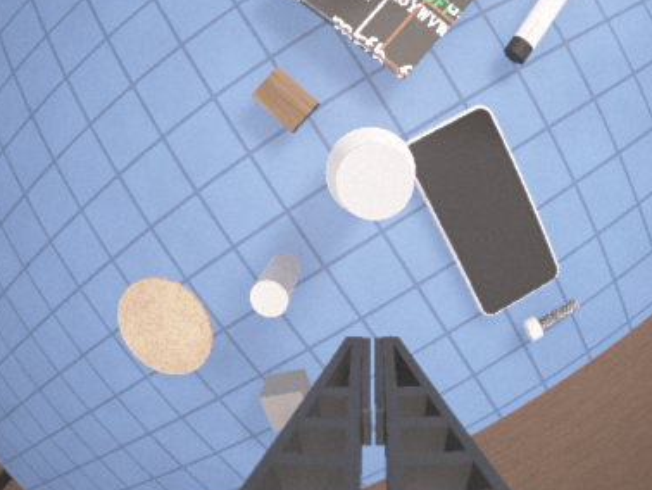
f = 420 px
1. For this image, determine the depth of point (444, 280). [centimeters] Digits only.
31
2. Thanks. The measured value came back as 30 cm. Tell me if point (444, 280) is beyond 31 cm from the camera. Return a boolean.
false
